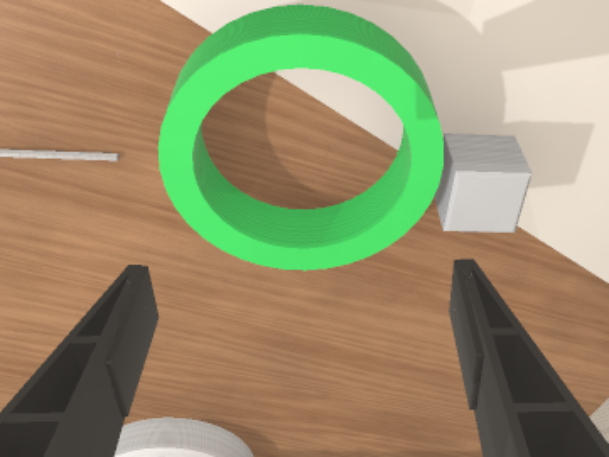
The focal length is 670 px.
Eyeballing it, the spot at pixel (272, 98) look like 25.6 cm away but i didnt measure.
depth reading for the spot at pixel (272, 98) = 24.4 cm.
